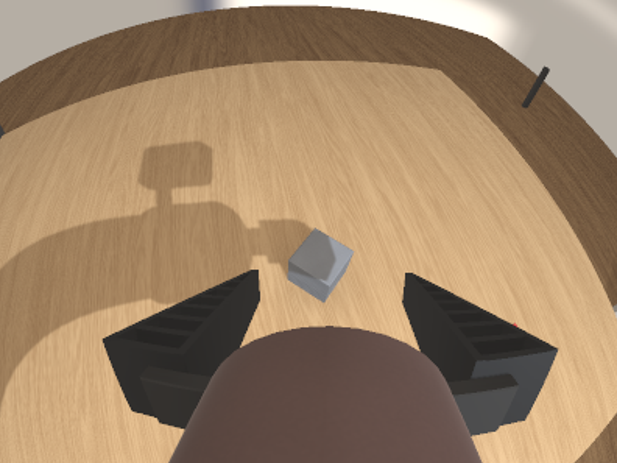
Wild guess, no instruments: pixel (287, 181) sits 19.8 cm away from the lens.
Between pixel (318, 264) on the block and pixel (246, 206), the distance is 11.3 cm.
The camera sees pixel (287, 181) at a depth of 31.9 cm.
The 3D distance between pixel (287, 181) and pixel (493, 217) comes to 25.5 cm.
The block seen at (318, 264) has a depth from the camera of 22.3 cm.
